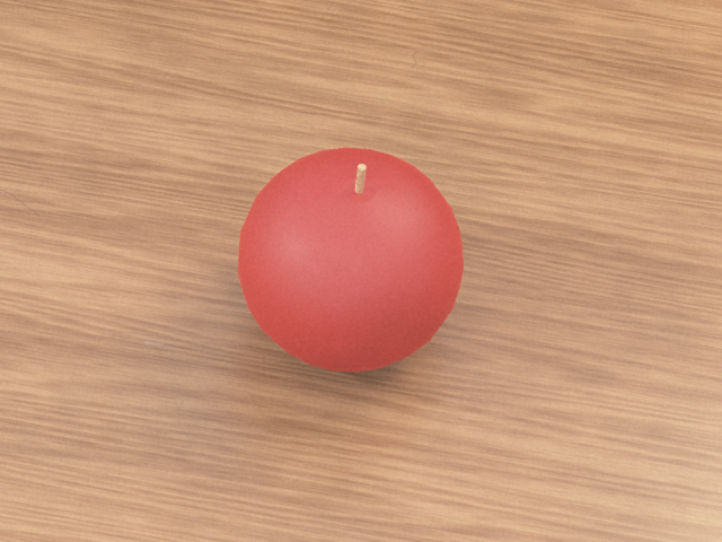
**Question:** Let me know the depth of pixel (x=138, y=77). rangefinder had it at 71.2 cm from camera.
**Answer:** The camera is 71.2 cm from pixel (x=138, y=77).

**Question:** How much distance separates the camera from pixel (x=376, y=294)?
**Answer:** That's 58.2 cm.

